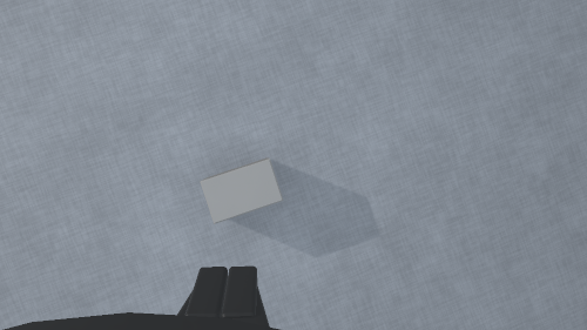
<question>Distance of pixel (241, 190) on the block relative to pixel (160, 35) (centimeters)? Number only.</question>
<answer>15.2</answer>
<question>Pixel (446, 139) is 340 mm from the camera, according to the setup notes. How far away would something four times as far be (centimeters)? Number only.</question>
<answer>136</answer>
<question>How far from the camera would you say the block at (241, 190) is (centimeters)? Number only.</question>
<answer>27.7</answer>
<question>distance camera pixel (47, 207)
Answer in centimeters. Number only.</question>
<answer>29.8</answer>
